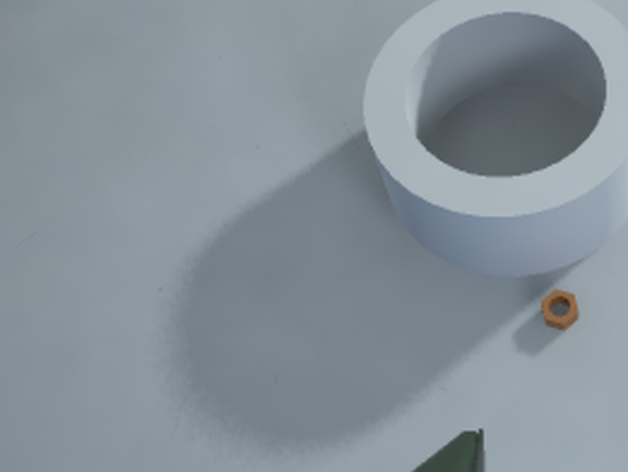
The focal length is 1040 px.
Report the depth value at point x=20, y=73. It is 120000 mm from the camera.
That 120000 mm doesn't fit this picture. I'd estimate 513 mm.
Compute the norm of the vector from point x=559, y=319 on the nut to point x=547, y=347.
12 mm
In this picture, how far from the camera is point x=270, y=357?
405 mm
